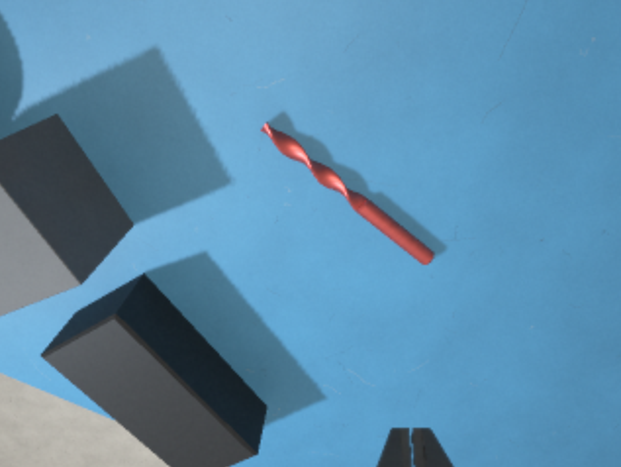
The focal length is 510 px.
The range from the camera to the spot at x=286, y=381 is 0.272 m.
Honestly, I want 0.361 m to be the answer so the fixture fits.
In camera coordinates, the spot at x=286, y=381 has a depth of 0.272 m.
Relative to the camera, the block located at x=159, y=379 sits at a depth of 0.23 m.
